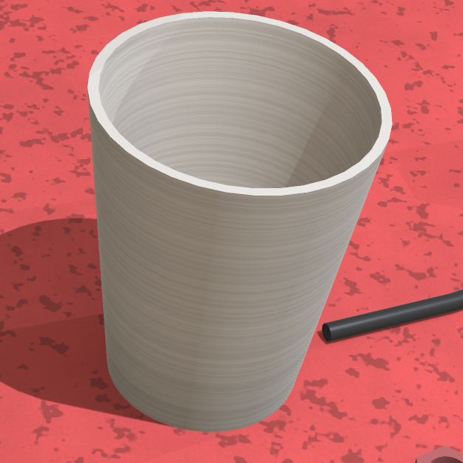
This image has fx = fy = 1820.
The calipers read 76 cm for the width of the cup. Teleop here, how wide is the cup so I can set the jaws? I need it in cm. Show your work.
76 cm can't be right, so I'll go by the picture.
Distance ≈ 52.3 cm
Edges: (98, 229), (361, 210)
Size in the image = √((361 − 98)² + (229 − 210)²) = 264 px
Real size = distance × size in the image / focal length = 52.3 × 264 / 1820 = 7.6 cm
